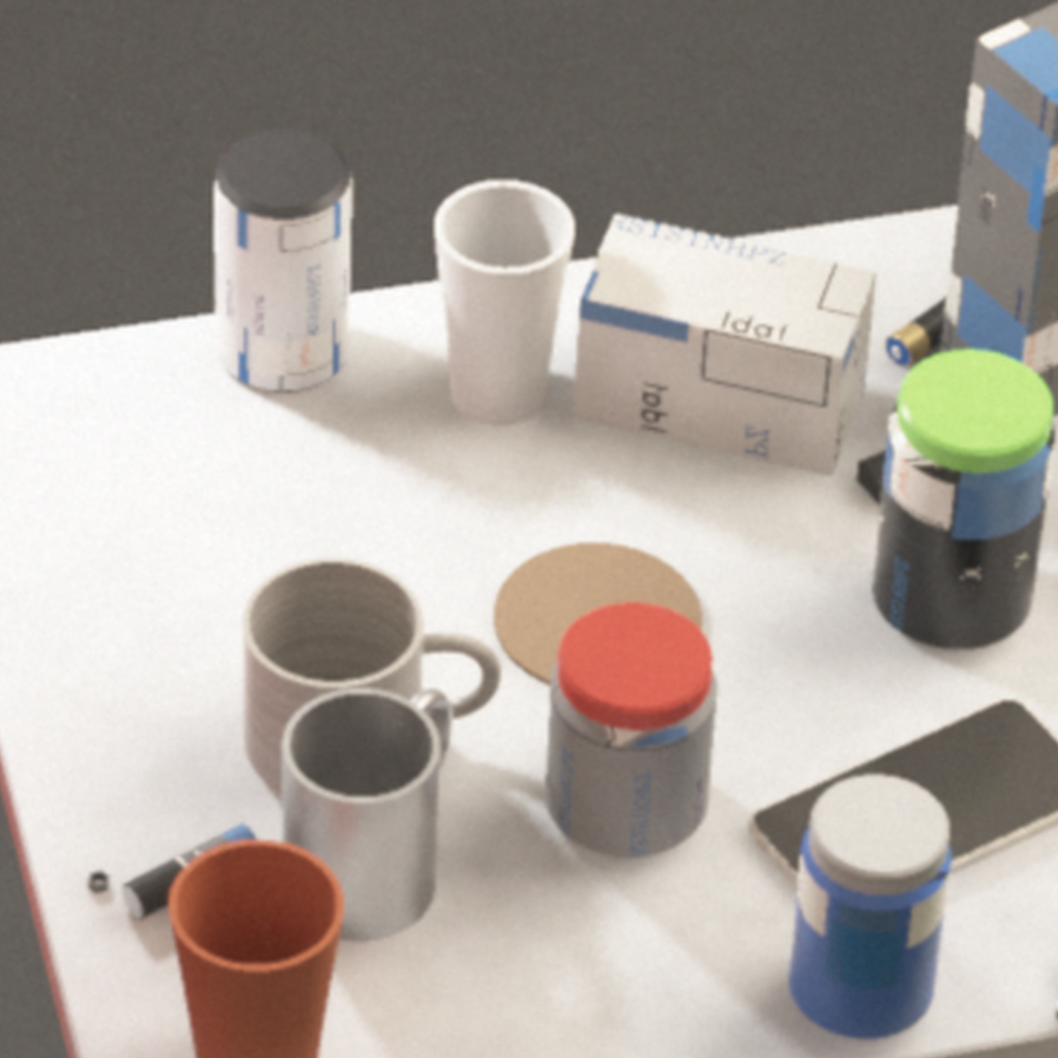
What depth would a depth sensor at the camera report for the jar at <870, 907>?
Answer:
~2.37 m
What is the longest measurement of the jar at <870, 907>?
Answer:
~0.12 m
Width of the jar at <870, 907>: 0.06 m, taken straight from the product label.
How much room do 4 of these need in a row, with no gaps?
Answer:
0.24 m
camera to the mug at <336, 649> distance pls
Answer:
~2.48 m
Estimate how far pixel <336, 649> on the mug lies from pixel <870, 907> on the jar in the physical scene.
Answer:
~0.32 m
